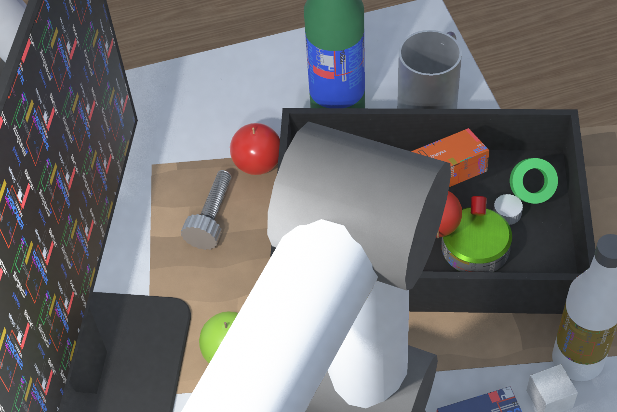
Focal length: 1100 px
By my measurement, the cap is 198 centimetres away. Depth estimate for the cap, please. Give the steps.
Depth: about 198.0 cm (given)
So the depth is 198.0 cm.
